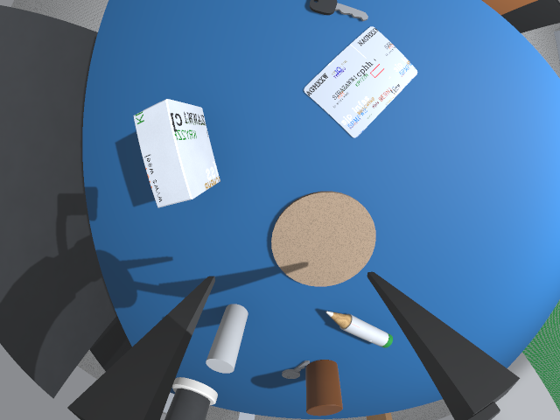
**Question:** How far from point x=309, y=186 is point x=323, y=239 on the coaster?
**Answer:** 4.5 cm.

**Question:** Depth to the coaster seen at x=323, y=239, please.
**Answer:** 17.8 cm.

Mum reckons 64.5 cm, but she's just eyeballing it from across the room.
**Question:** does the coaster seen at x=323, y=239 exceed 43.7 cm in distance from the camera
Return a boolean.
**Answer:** False

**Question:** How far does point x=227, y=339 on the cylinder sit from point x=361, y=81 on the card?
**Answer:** 24 cm.

